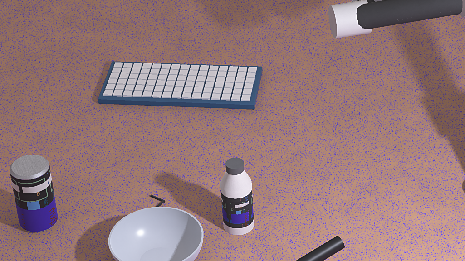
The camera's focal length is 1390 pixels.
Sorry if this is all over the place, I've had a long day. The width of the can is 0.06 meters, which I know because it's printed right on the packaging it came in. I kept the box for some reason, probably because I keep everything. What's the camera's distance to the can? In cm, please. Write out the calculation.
Physical size = 6.0 cm (your figure)
Edge pixels: (14, 196), (53, 190)
Apparent size = √((53 - 14)² + (196 - 190)²) = 39 px
Distance from the camera = focal length · physical size / apparent size = 1390 · 6.0 / 39 = 213.8 cm
